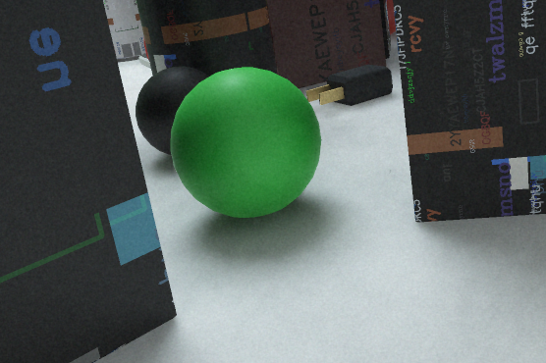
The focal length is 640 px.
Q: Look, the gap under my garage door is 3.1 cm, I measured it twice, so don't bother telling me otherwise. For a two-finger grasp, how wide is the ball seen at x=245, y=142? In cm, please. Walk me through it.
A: Depth ≈ 21.1 cm
Edge pixels: (192, 89), (299, 195)
Apparent size = √((299 - 192)² + (195 - 89)²) = 151 px
Actual size = depth × apparent size / focal length = 21.1 × 151 / 640 = 5.0 cm
